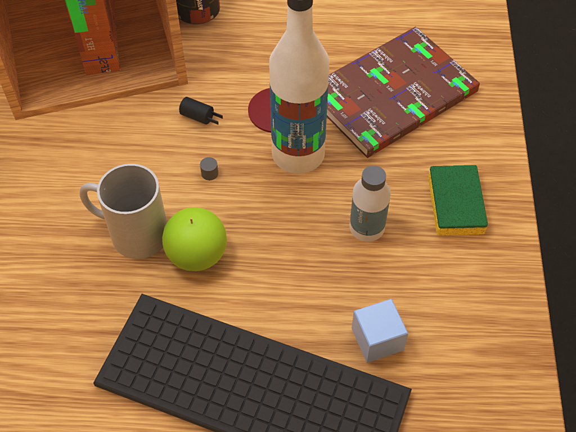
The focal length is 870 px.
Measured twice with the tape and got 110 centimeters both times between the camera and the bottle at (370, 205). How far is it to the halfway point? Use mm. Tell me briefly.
Going by the figure you gave, it's 550 millimetres.
